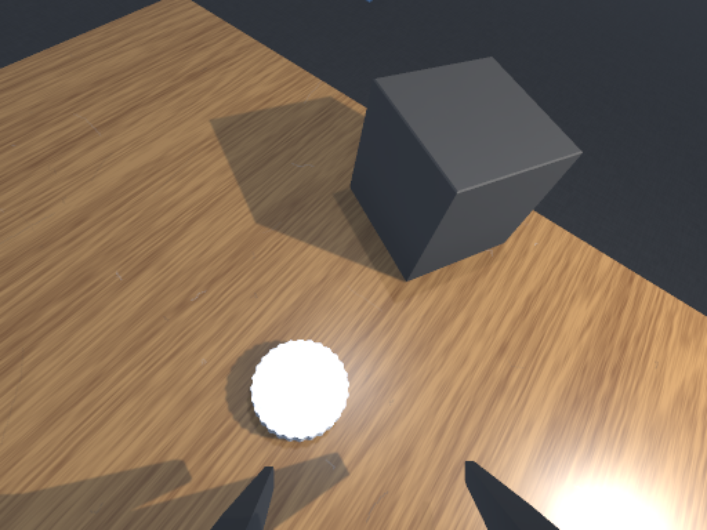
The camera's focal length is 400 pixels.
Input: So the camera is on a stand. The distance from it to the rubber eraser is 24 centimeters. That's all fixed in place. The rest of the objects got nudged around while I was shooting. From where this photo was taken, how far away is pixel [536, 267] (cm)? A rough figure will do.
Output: 28 centimeters
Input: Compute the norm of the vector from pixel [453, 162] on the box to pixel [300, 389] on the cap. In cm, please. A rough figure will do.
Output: 13 centimeters
